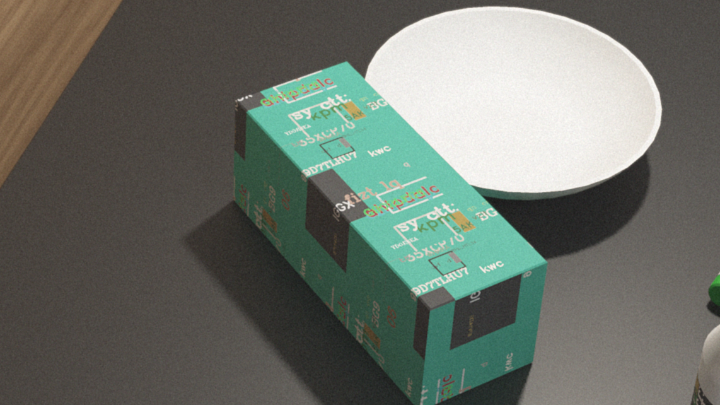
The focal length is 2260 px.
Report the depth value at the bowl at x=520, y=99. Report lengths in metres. approximately 1.343 m
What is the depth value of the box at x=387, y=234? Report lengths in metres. approximately 1.143 m
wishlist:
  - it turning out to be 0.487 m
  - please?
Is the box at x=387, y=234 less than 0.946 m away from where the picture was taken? nope
